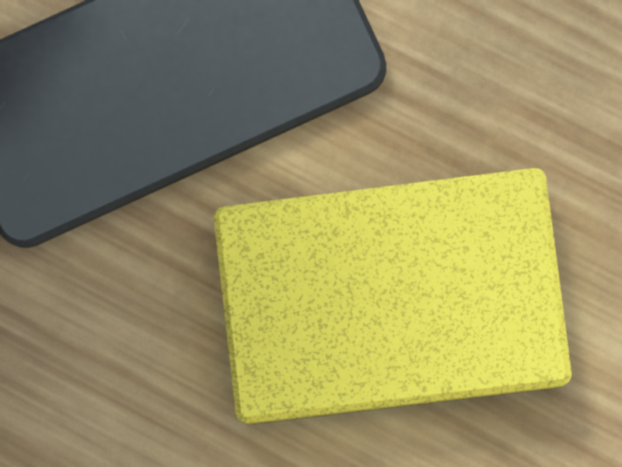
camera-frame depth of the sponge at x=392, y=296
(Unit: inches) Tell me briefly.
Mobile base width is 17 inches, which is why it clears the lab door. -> Its depth is about 28.8 inches.
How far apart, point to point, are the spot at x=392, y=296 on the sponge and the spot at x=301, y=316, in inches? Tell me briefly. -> Estimated: 1.2 inches.
